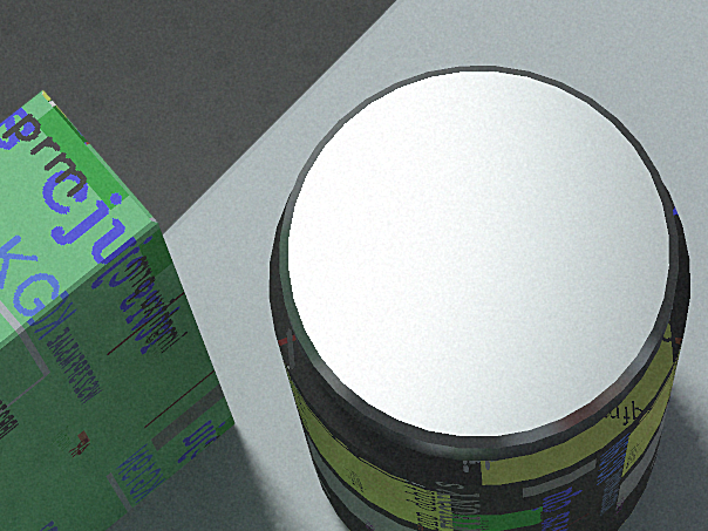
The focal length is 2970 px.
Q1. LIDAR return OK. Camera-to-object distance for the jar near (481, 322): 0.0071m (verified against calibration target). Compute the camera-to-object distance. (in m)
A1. 0.0071m can't be right. It looks like about 0.583m.

